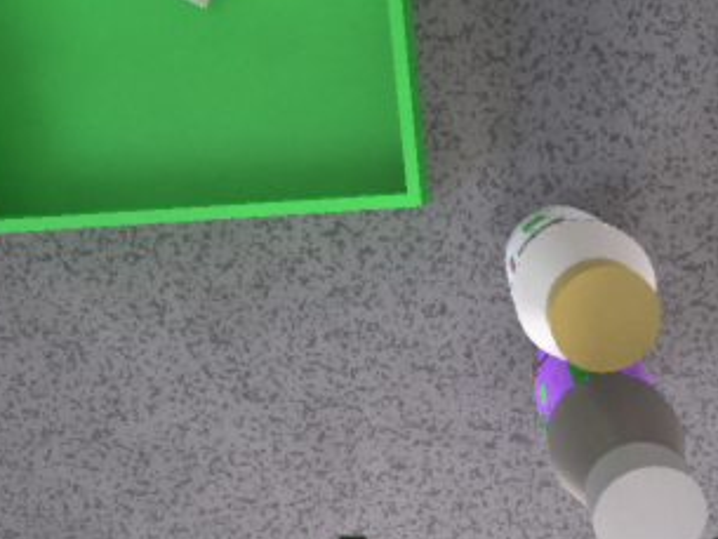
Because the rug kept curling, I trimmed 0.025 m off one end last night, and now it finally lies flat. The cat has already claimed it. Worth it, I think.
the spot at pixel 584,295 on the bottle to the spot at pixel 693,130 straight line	0.124 m
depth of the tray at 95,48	0.26 m
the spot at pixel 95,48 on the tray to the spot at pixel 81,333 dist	0.118 m
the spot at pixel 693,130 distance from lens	0.219 m
